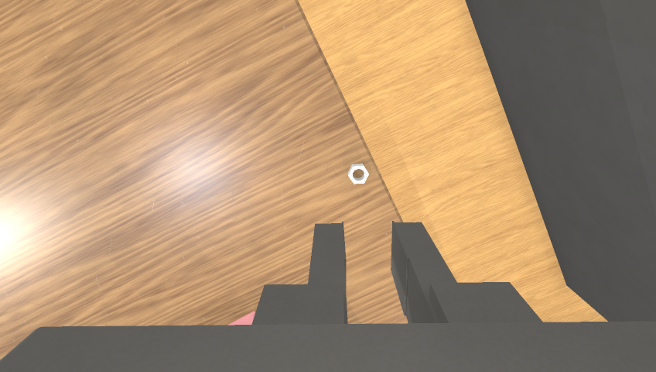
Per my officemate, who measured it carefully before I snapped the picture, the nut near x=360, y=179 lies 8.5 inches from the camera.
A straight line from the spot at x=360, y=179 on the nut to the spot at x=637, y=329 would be 6.7 inches long.
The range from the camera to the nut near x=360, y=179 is 8.5 inches.
